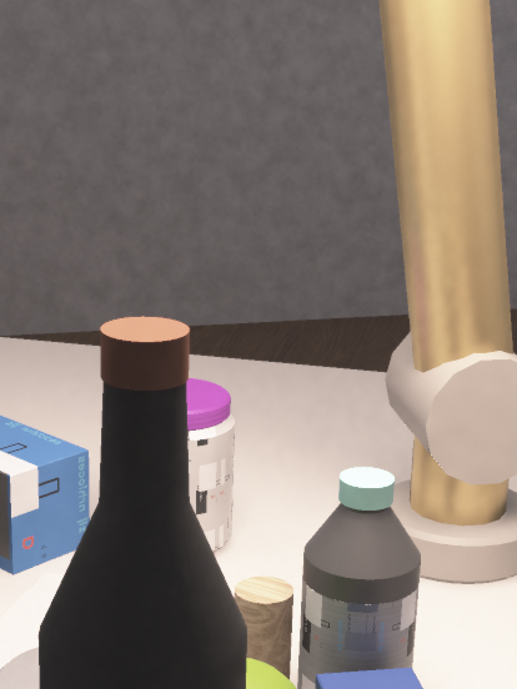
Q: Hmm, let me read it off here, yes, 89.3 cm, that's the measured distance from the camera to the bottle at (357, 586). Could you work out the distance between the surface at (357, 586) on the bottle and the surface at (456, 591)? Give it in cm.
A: approx. 28.4 cm
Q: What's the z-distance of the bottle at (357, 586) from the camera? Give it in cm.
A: 89.3 cm
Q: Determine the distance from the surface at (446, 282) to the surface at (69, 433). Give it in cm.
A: approx. 52.5 cm
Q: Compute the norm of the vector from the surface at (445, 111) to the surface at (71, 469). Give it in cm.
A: approx. 42.9 cm
